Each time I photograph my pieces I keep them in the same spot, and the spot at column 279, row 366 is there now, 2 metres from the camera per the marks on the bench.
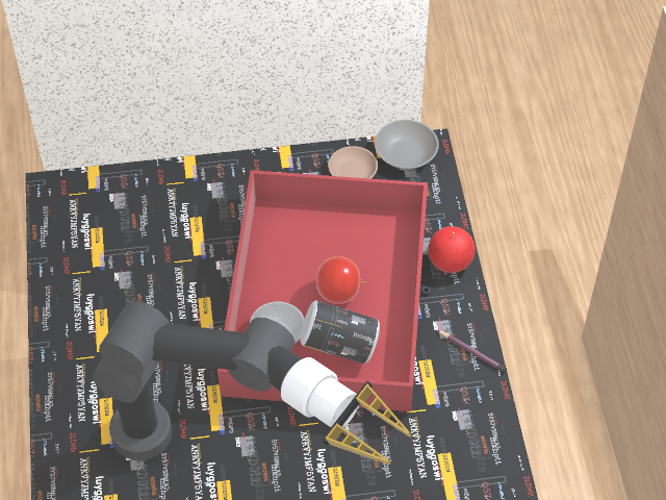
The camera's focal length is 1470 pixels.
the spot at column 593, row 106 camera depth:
3.68 metres
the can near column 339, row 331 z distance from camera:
2.26 metres
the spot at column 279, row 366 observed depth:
2 metres
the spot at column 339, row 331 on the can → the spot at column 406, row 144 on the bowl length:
0.47 metres
